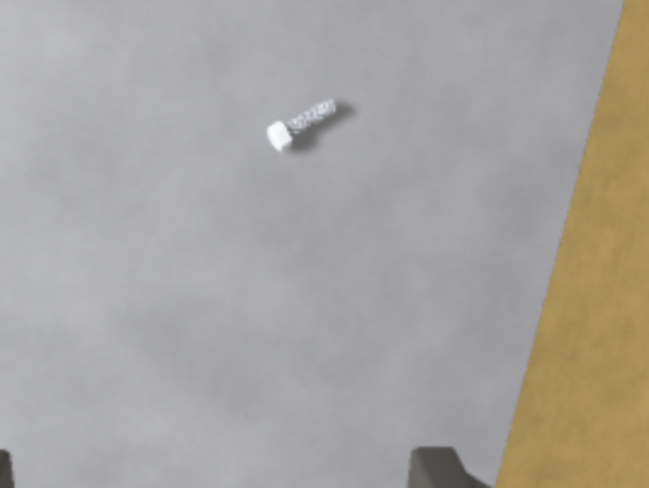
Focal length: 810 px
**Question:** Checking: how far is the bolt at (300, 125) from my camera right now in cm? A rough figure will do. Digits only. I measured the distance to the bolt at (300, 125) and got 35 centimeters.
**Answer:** 35

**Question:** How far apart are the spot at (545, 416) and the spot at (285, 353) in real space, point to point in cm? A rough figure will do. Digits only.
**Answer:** 87

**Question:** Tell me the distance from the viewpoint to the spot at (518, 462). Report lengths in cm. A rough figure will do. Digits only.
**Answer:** 115

